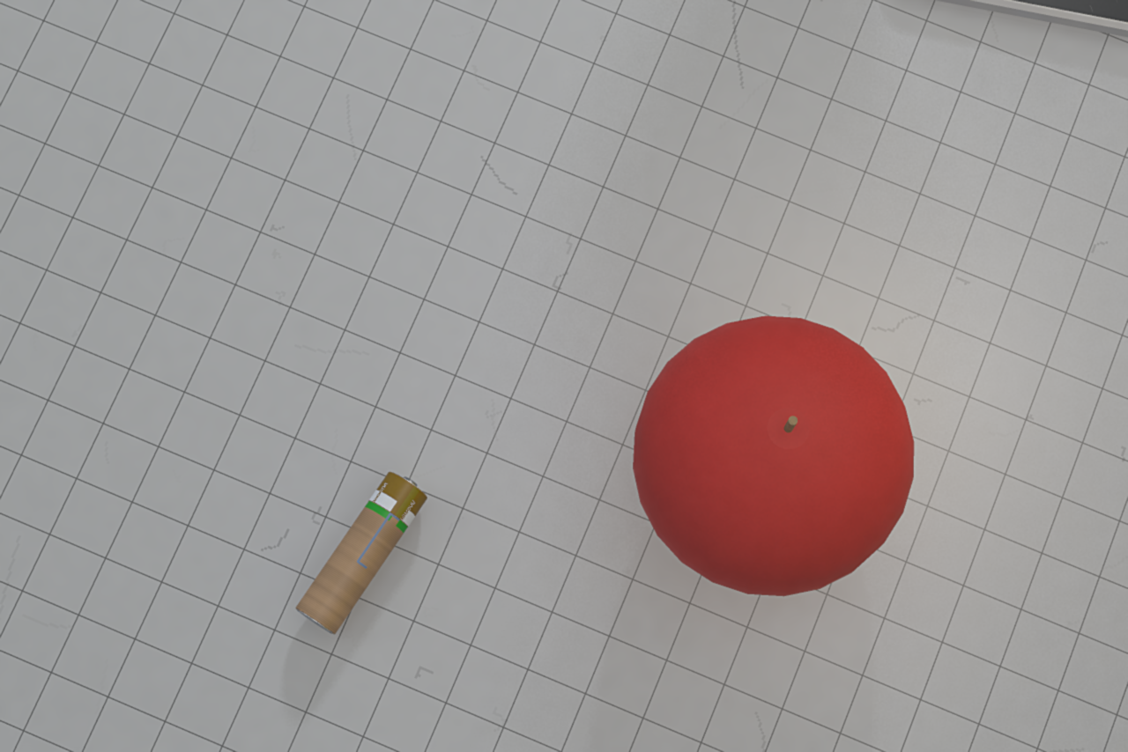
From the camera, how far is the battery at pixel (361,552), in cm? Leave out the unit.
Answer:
63.6
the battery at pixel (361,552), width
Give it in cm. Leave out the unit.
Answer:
1.4
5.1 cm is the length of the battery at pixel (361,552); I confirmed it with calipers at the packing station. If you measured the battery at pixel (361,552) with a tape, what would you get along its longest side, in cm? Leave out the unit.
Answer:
5.1
